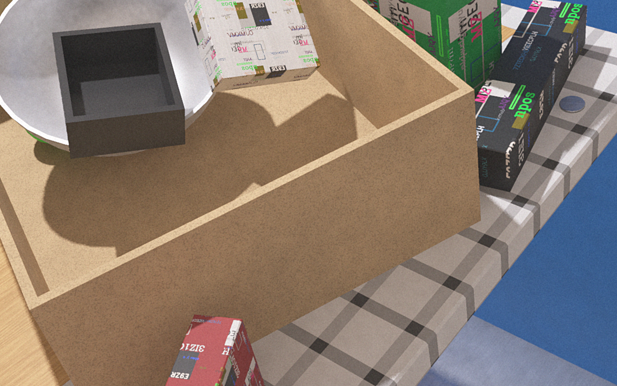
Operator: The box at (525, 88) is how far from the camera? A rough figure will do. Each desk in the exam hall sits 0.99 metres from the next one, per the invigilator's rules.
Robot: about 0.7 metres
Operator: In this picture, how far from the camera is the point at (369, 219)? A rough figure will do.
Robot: about 0.6 metres
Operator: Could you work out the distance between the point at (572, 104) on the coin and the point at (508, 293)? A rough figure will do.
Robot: about 0.9 metres
